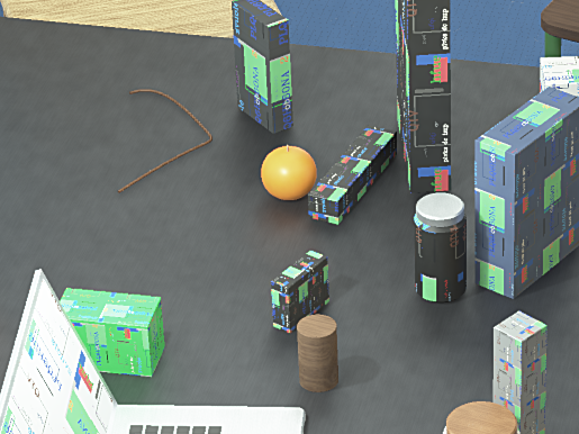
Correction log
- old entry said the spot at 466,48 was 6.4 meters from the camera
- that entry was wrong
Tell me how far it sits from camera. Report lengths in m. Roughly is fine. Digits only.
5.1
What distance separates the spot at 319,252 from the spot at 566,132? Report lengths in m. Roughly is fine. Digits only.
0.4
